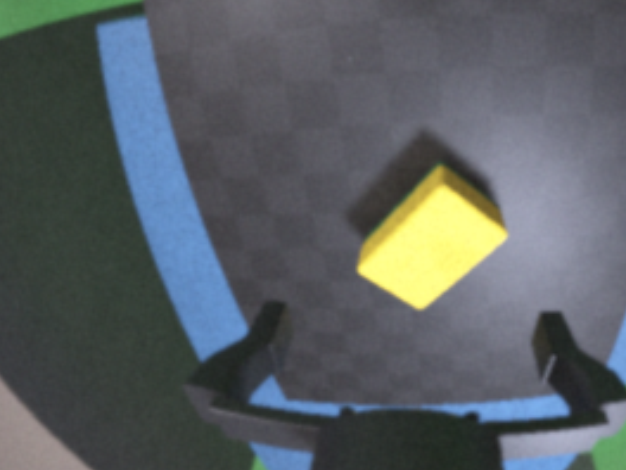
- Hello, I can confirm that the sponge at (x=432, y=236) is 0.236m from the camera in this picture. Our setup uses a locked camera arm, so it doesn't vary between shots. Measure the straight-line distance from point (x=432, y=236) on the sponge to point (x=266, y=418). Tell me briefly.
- 0.161m
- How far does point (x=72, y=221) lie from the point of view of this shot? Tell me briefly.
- The camera is 0.509m from point (x=72, y=221).
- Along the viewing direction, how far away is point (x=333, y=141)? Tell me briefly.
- That's 0.253m.
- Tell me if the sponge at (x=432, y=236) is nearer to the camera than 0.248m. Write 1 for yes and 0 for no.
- 1
